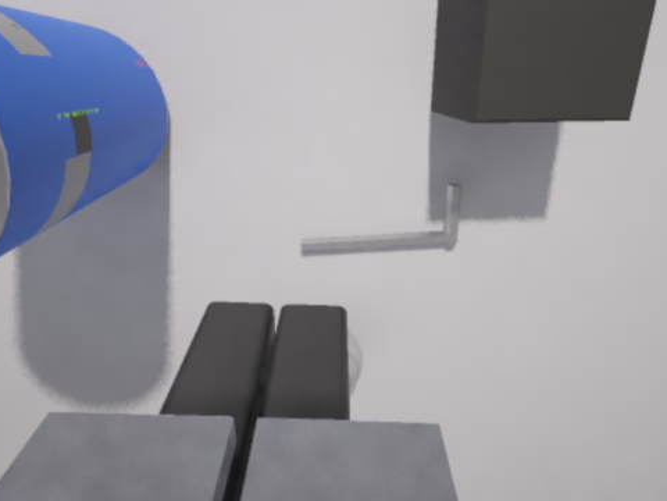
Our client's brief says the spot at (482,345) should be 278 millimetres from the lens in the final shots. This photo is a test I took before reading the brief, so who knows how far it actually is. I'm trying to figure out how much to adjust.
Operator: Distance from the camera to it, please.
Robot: 255 millimetres
